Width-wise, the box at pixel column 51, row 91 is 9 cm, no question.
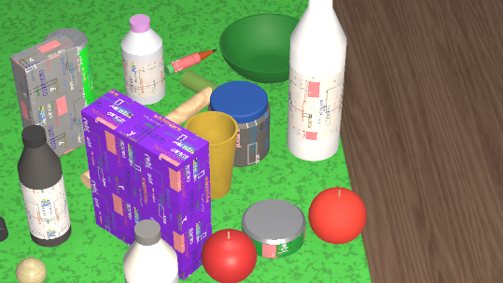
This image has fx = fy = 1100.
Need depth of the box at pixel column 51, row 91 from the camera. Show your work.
Actual size ~ 9.0 cm, as given
Opposite edges: (19, 102), (83, 90)
Size in pixels = sqrt((83 - 19)**2 + (102 - 90)**2) = 65 px
Depth = focal length * actual size / size in pixels = 1100 * 9.0 / 65 = 152.3 cm
